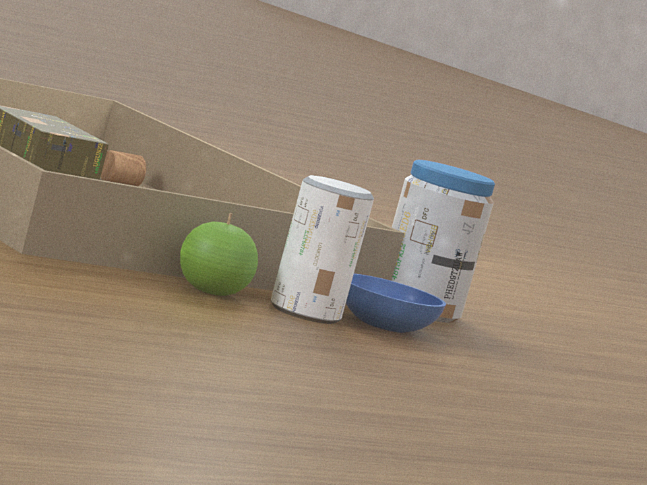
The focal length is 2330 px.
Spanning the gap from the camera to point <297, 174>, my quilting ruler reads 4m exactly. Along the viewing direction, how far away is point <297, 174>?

That's 4m.

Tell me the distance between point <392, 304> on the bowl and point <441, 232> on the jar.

0.2m

